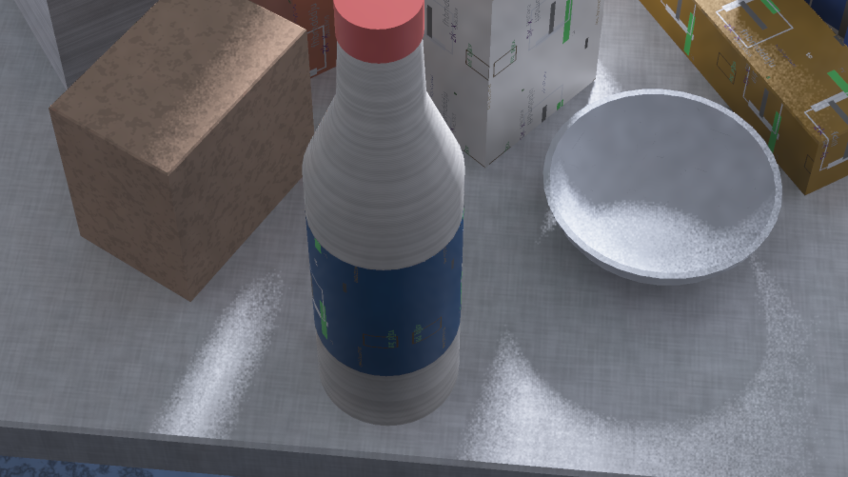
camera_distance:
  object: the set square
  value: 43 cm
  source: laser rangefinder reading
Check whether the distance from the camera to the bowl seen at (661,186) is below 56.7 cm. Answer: nope
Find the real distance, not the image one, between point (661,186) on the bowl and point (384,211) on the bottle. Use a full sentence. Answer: Between point (661,186) on the bowl and point (384,211) on the bottle, the distance is 22.2 cm.
